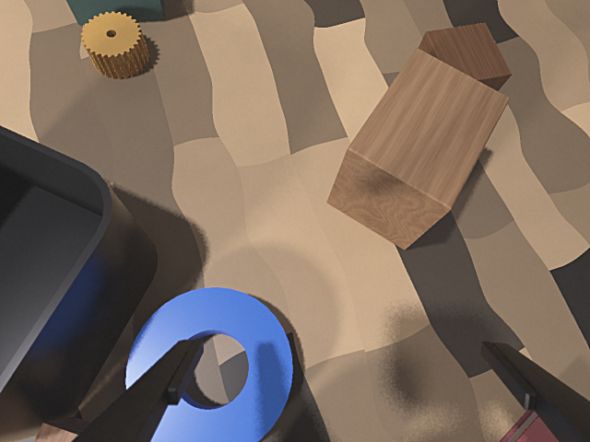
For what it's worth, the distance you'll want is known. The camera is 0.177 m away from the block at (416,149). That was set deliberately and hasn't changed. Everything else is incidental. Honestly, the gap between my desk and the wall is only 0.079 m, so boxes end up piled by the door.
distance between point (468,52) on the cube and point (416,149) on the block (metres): 0.09
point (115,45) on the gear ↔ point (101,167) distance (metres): 0.068
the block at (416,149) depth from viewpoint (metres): 0.177
